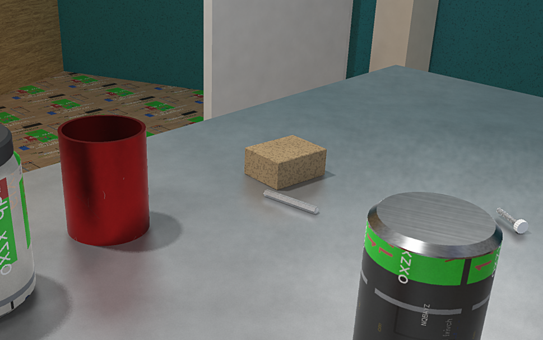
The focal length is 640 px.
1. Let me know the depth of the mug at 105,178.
496 millimetres
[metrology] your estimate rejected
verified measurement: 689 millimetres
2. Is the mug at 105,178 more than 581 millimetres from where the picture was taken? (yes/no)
Yes
